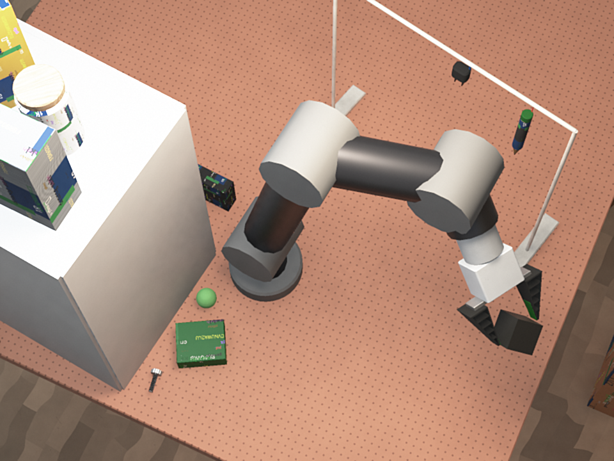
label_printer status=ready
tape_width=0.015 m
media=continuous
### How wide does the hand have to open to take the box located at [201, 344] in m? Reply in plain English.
In reality, the box located at [201, 344] is 0.08 m wide.

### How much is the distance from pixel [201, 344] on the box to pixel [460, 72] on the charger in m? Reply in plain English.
The distance from pixel [201, 344] on the box to pixel [460, 72] on the charger is 0.62 m.

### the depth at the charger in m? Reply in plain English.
The charger is at a depth of 1.63 m.

